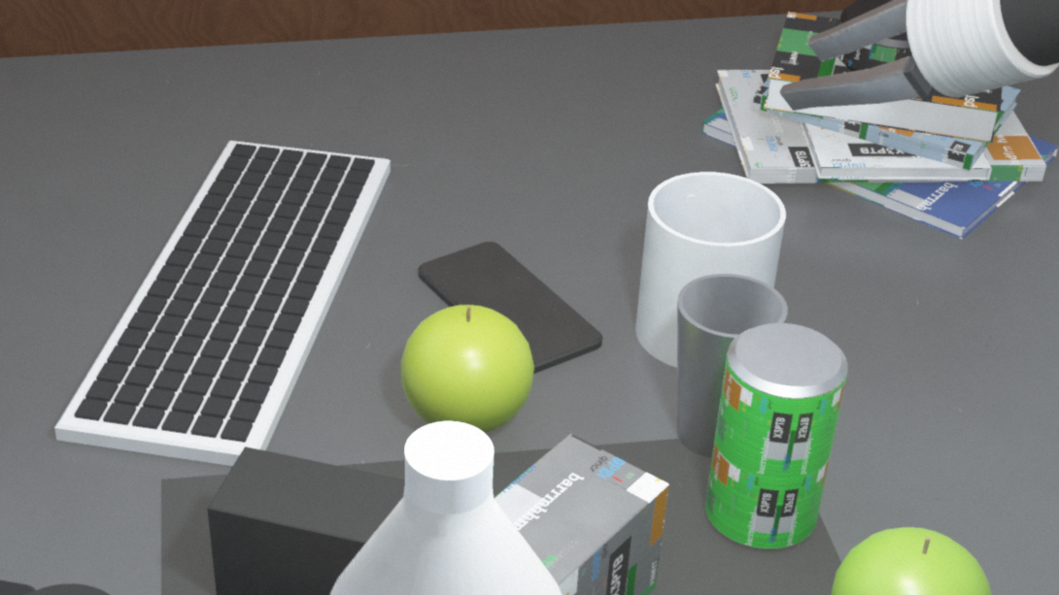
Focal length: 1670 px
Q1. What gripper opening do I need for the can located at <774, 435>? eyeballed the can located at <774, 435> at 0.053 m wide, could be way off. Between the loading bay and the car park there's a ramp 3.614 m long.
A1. ~0.064 m

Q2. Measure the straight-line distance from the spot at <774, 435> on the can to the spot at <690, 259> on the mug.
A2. ~0.179 m

